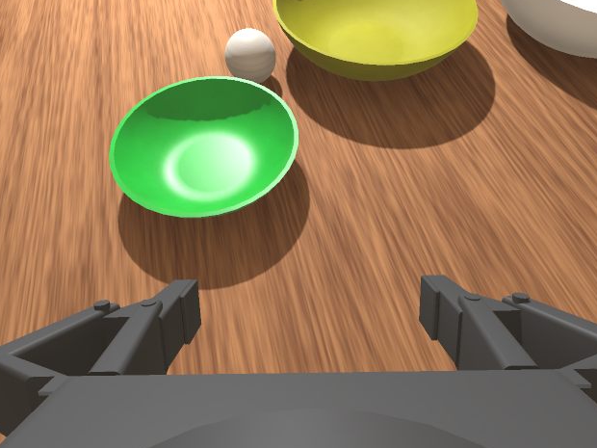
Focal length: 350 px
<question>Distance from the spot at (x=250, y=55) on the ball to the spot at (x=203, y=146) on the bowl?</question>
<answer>Looks like 0.082 meters.</answer>
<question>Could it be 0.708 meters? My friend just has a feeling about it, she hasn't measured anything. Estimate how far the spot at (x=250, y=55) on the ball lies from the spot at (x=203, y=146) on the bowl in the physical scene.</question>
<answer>Close to 0.082 meters.</answer>
